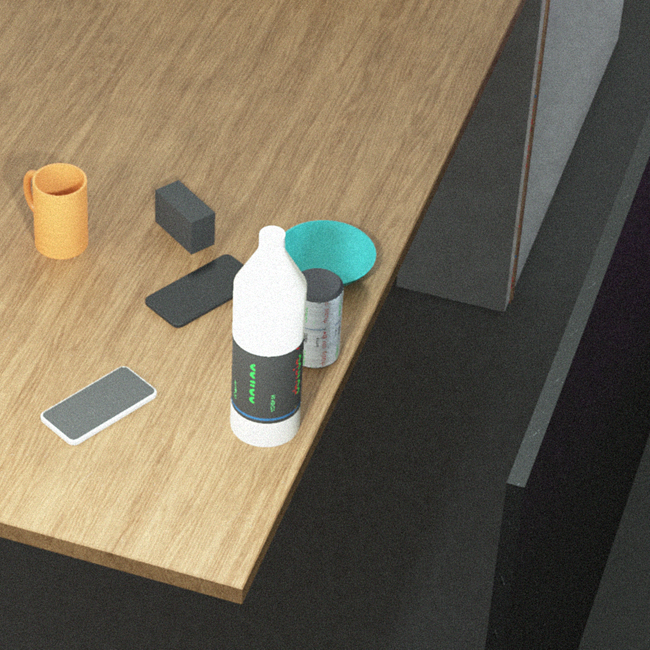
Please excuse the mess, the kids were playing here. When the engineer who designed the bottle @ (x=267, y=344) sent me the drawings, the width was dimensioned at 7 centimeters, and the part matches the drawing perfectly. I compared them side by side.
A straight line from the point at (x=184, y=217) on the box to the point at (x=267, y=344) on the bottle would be 34 centimeters long.
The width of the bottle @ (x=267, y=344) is 7 centimeters.
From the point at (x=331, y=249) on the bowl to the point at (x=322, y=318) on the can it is 21 centimeters.
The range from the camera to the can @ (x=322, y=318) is 262 centimeters.
